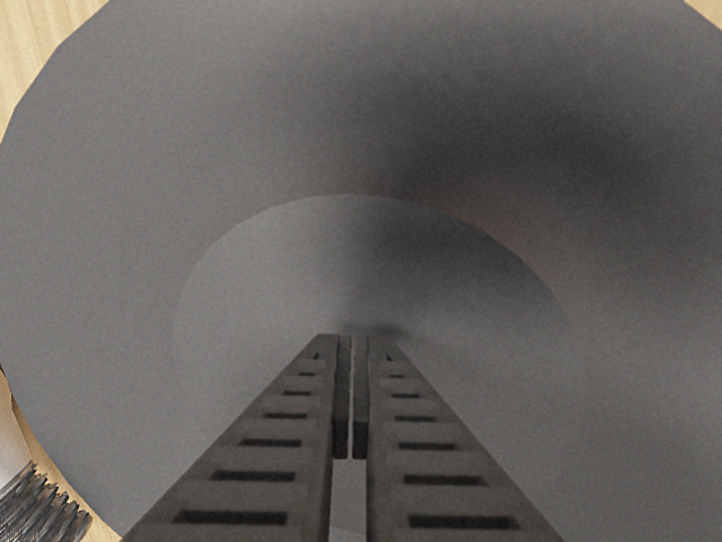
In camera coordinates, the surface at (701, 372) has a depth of 68 millimeters.
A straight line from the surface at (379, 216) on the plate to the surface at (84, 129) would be 53 millimeters long.
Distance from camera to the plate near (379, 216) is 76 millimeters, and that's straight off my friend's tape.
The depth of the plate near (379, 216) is 76 millimeters.
